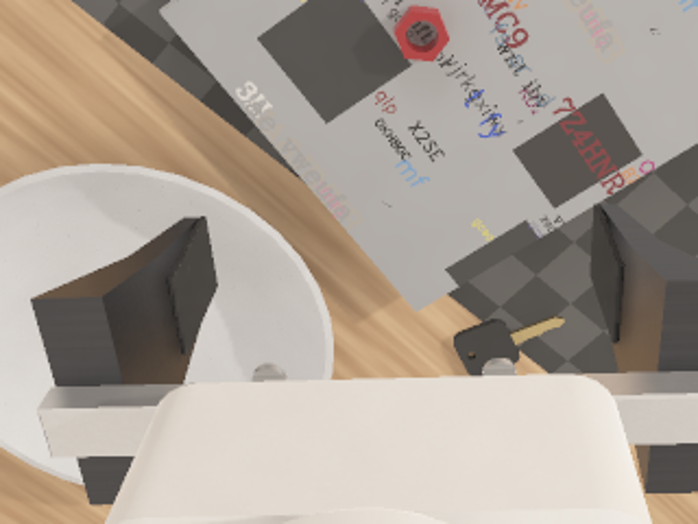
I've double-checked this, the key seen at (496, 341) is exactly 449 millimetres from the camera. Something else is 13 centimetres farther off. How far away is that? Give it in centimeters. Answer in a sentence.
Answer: It works out to 57.9 centimetres.
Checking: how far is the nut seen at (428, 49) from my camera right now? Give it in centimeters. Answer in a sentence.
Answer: Relative to the camera, the nut seen at (428, 49) sits at a depth of 34 centimetres.
